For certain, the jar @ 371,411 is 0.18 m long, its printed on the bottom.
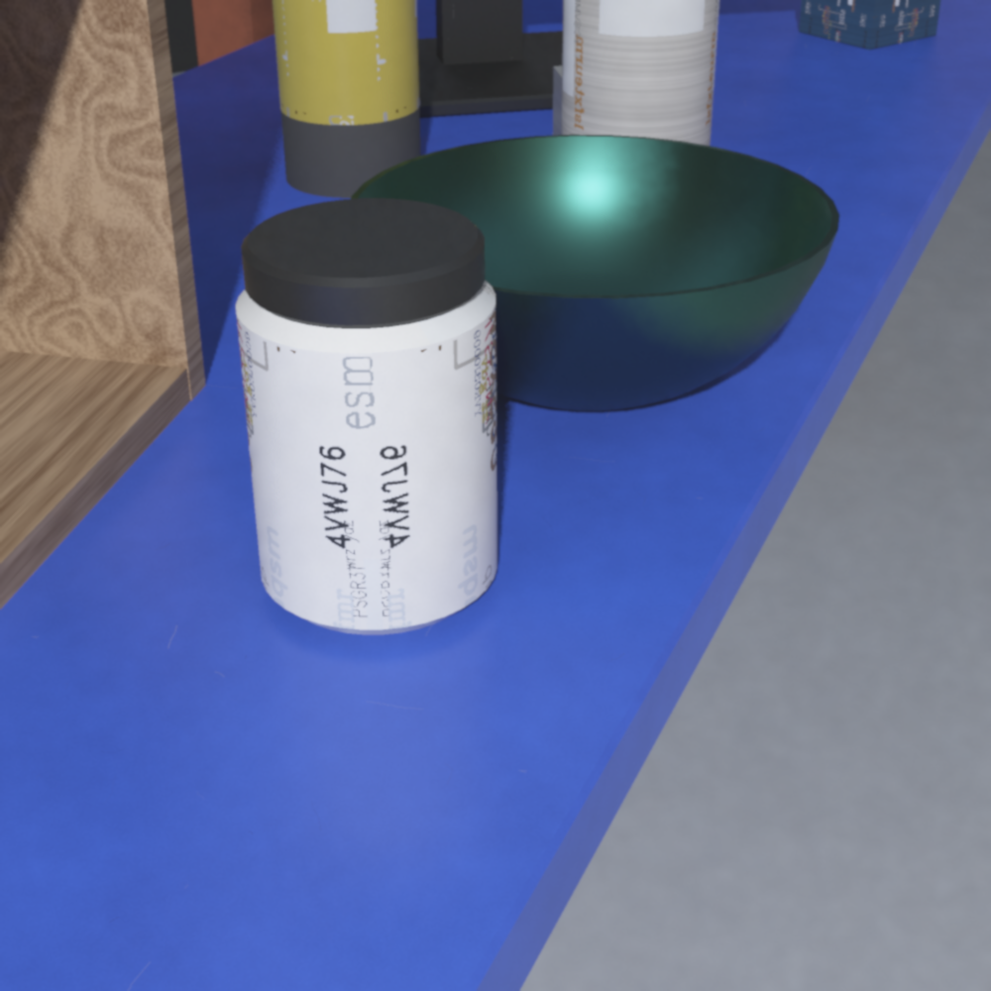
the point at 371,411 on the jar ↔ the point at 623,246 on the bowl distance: 0.4 m.
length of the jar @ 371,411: 0.18 m.
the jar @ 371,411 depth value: 0.59 m.
